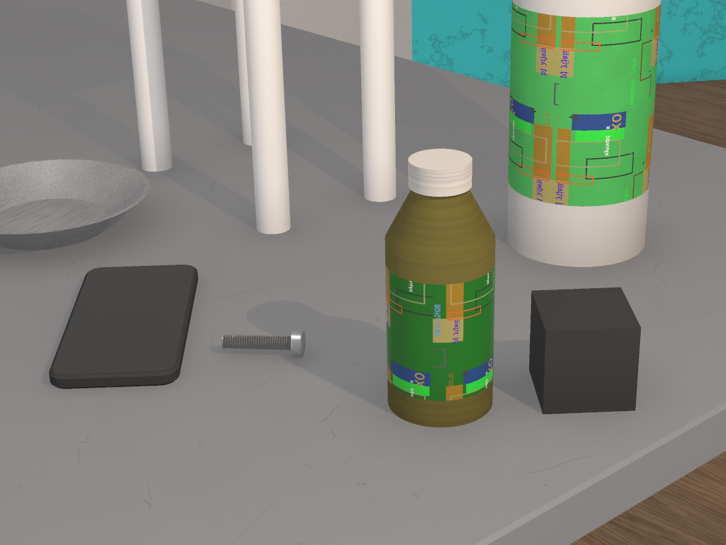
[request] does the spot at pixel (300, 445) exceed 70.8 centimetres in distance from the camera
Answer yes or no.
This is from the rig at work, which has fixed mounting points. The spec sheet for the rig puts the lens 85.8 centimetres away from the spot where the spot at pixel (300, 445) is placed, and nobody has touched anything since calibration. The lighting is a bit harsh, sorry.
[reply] yes
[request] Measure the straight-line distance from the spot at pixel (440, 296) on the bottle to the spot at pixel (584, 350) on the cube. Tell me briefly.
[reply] Straight line: 10.5 centimetres.
